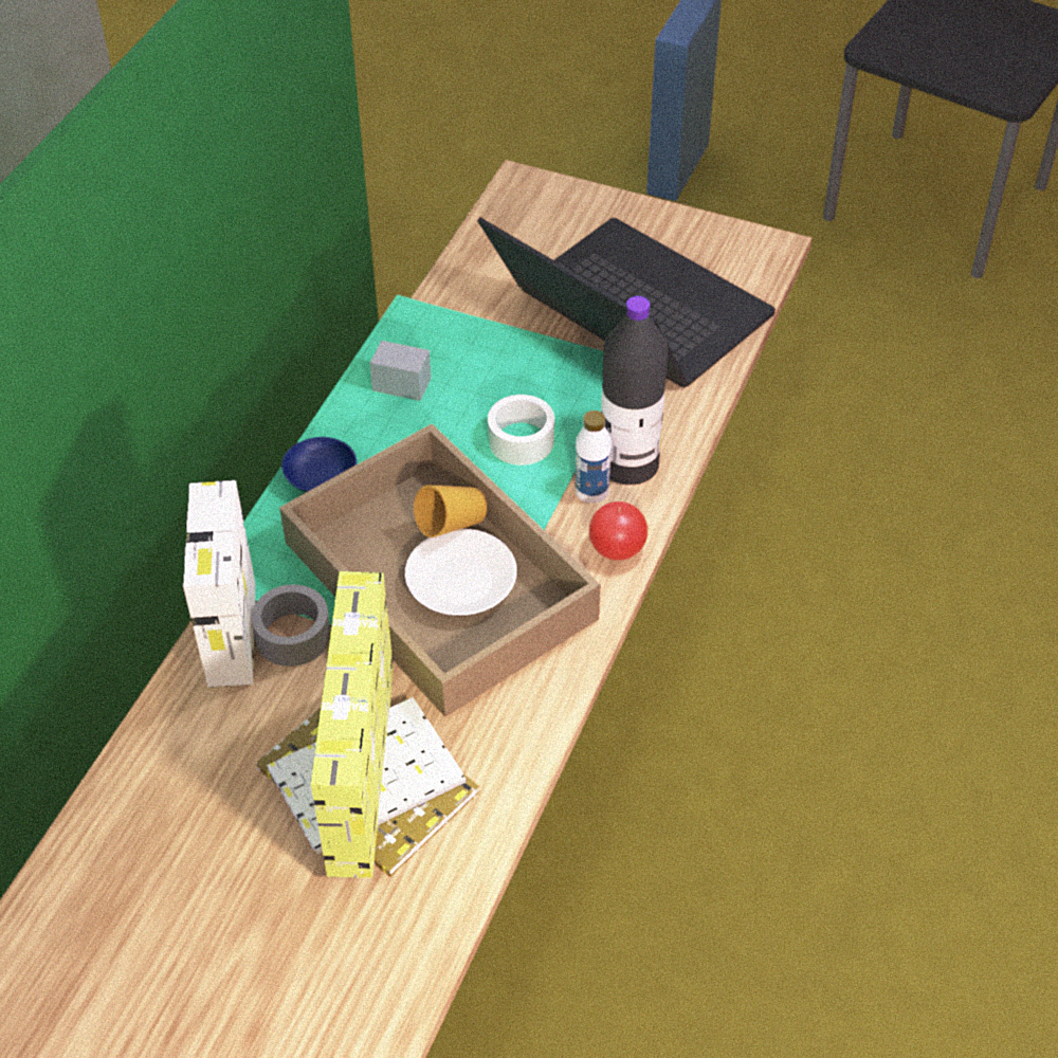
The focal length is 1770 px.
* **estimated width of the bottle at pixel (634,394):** 0.3 ft
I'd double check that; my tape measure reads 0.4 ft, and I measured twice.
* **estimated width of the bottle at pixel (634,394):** 0.4 ft
